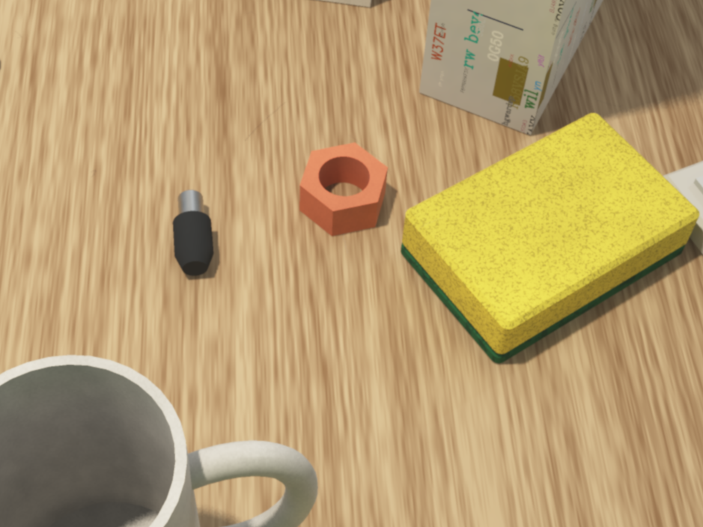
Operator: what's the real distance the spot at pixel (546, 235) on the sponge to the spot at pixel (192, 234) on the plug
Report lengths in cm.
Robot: 13.6
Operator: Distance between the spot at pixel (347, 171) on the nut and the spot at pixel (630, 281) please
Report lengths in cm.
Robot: 12.3
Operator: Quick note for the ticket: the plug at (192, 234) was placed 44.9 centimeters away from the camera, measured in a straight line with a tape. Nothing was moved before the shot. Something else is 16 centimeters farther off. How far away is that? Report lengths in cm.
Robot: 60.9
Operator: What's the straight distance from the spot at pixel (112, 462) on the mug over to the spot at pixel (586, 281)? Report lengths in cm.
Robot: 18.3
